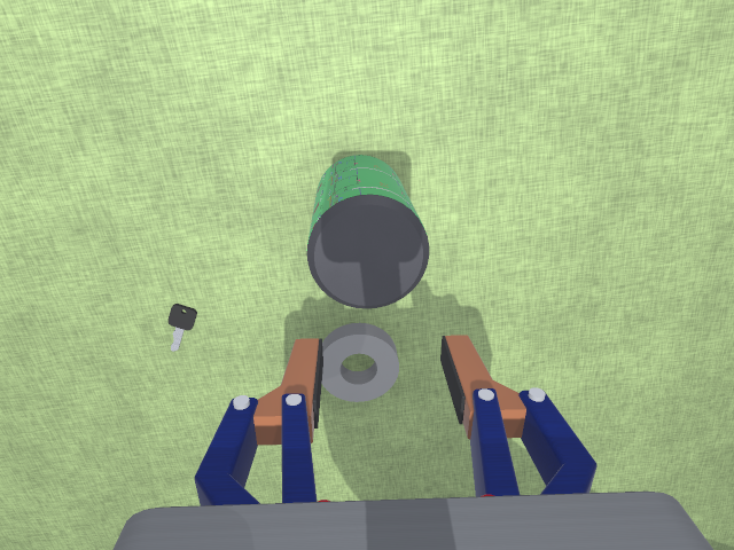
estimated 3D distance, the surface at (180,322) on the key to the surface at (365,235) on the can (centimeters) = 22.3
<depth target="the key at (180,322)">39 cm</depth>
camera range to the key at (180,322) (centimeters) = 39
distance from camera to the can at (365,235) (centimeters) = 24.2
